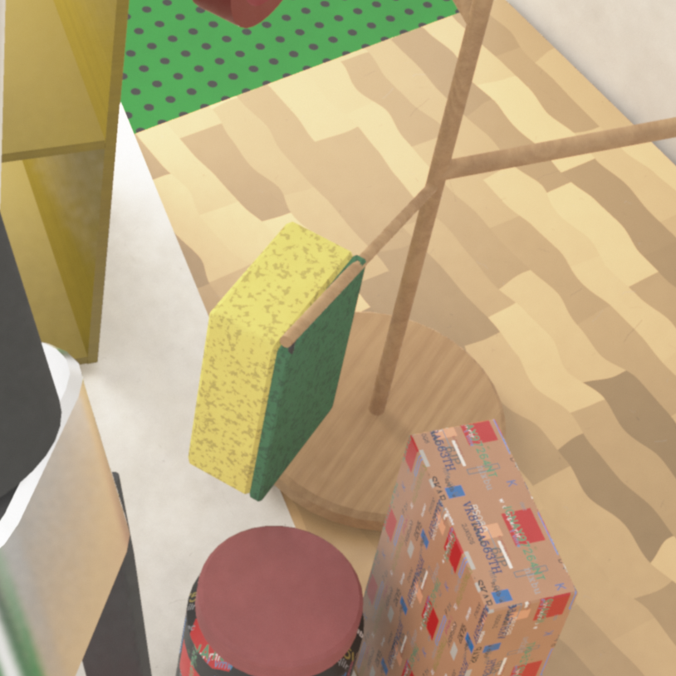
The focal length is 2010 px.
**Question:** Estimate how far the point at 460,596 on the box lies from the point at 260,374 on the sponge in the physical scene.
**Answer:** 12.4 cm

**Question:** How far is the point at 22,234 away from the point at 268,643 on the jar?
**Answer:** 34.8 cm

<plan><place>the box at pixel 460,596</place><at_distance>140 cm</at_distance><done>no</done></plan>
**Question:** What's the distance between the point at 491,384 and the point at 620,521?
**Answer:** 10.1 cm

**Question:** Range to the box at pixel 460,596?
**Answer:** 82.2 cm

